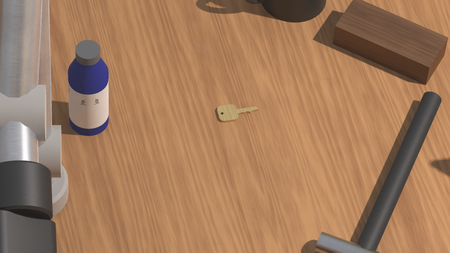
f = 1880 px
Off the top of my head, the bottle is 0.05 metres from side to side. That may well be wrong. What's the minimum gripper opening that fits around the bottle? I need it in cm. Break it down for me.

Distance from the camera ≈ 230.1 cm
Endpoints: (68, 87), (108, 87)
Size in pixels = 108 − 68 = 40 px
Physical size = distance from the camera × size in pixels ÷ focal length = 230.1 × 40 ÷ 1880 = 4.9 cm
